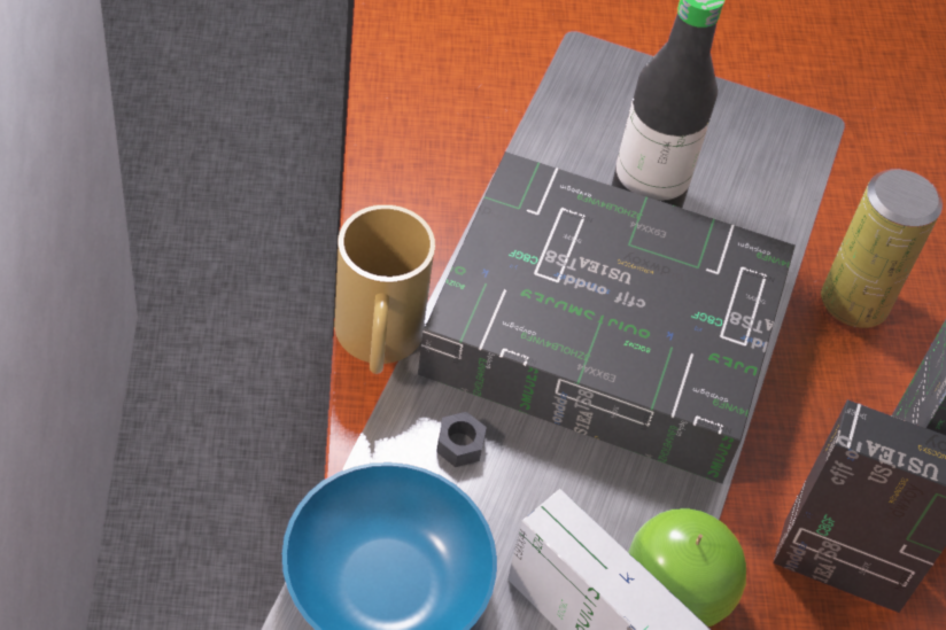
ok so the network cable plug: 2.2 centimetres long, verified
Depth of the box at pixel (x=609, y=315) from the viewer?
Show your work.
Actual span ≈ 23.0 cm
Edge pixels: (457, 257), (761, 365)
Span in the image = √((761 − 457)² + (365 − 257)²) = 323 px
Focal length ≈ 1560 px
Distance = focal length × actual span / span in the image = 1560 × 23.0 / 323 = 111.1 cm
